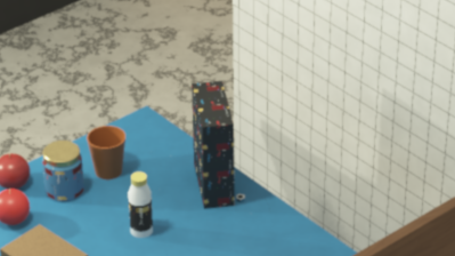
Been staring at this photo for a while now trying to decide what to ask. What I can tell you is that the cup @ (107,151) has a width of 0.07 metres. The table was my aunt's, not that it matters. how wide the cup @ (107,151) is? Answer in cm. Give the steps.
Physical span = 7.0 cm (from the question)
There's nothing to calculate: the width is 7.0 cm.
